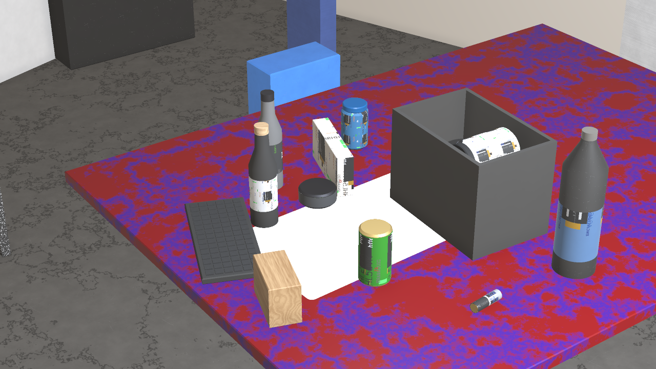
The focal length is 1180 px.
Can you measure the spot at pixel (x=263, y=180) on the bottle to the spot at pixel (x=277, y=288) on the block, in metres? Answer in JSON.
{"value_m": 0.35}
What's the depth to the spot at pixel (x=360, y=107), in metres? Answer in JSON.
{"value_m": 2.77}
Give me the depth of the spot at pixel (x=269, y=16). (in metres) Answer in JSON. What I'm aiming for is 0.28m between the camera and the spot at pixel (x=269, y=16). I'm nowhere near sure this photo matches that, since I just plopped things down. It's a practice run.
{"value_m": 5.74}
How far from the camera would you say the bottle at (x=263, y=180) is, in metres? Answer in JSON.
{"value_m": 2.46}
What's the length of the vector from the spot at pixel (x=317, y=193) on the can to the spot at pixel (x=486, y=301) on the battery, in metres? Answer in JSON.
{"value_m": 0.5}
